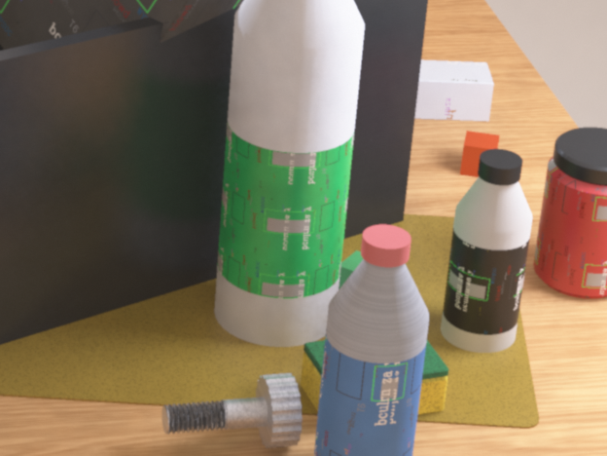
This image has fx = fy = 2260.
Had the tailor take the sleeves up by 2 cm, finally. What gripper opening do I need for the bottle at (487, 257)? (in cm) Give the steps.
Distance from the camera: about 158.5 cm
Edges: (450, 245), (526, 255)
Size in the image = sqrt((526 - 450)^2 + (255 - 245)^2) = 77 px
Real size = distance from the camera * size in the image / focal length = 158.5 * 77 / 2260 = 5.4 cm
